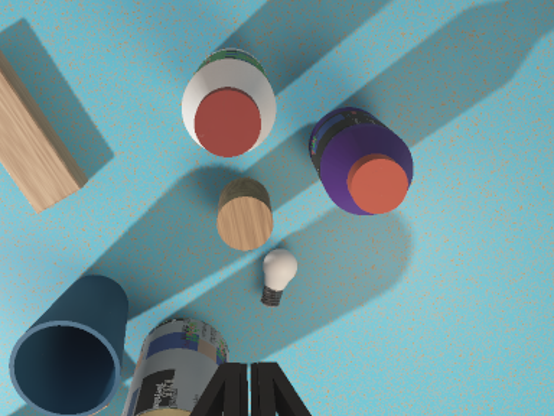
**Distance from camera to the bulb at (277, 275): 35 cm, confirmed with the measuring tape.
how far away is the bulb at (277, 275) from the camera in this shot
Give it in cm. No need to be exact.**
35 cm.

